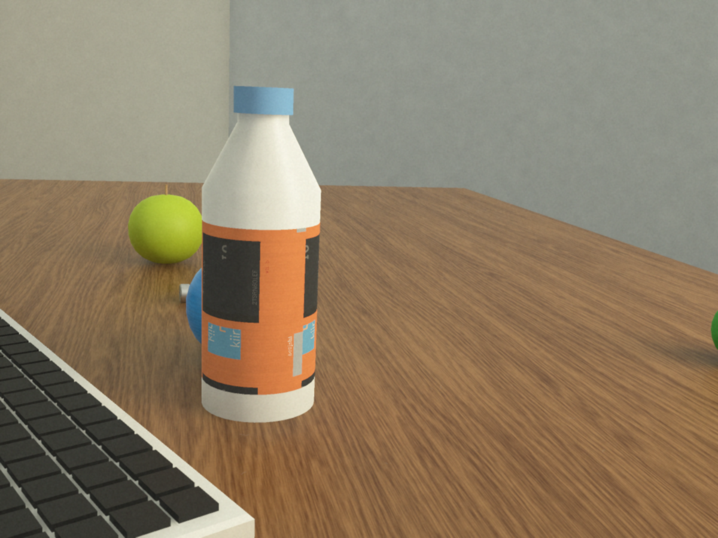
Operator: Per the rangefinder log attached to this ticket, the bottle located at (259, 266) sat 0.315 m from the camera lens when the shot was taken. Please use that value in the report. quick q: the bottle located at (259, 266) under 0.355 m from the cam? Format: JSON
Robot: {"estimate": true}
